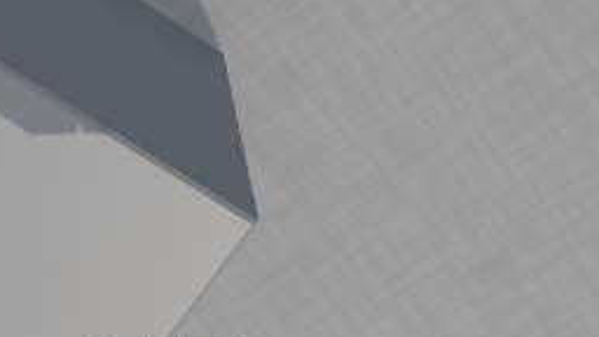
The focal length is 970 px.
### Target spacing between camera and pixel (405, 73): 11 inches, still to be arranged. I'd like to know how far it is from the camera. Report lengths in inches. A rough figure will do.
10 inches

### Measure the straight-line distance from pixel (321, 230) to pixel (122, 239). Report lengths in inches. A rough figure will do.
5 inches

